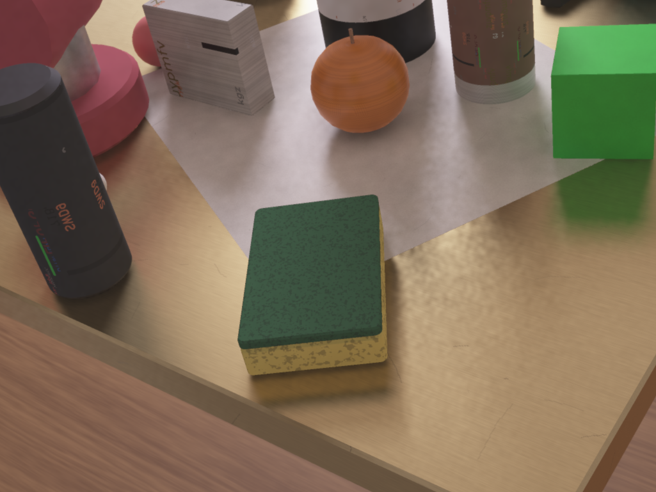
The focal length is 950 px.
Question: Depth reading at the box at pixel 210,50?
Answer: 68.5 cm

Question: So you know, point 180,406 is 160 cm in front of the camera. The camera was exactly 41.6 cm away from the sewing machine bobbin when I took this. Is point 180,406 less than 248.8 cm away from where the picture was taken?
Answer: yep

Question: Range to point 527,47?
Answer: 64.3 cm

